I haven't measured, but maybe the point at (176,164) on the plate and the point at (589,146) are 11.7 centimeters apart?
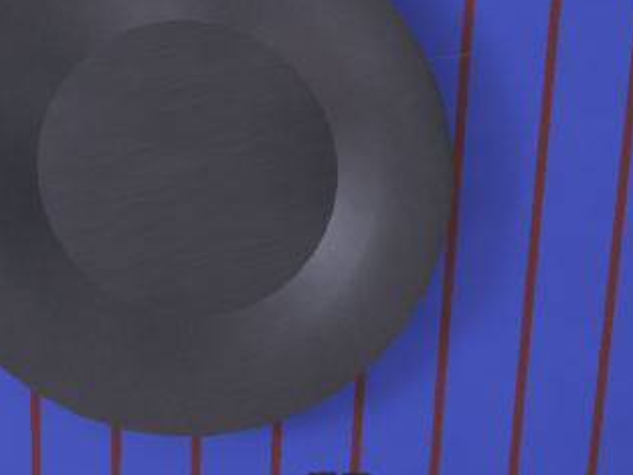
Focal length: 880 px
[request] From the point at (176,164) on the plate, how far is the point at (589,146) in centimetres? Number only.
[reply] 16.8
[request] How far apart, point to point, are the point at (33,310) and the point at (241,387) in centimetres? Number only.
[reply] 9
